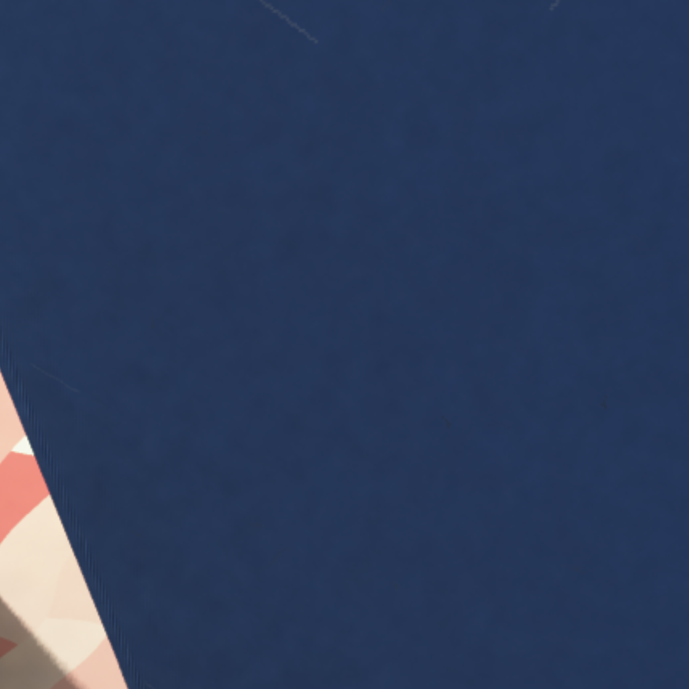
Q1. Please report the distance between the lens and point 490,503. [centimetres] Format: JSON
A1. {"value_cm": 27.6}

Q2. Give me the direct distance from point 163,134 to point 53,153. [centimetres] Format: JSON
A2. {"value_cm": 0.9}

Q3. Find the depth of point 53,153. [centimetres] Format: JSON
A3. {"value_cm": 26.5}

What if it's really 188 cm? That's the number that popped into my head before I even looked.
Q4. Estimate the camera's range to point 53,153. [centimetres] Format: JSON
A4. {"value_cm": 26.5}

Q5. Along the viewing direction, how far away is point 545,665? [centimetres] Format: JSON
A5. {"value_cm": 28.7}

